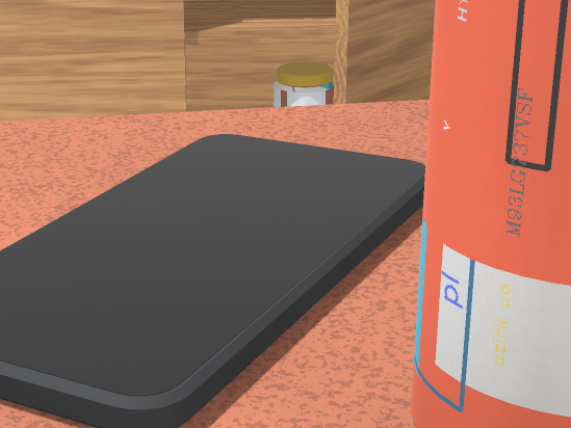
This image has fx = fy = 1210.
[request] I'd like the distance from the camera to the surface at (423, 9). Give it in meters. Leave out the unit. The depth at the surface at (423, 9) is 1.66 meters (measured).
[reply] 1.66
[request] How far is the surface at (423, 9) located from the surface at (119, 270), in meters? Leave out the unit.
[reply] 1.35
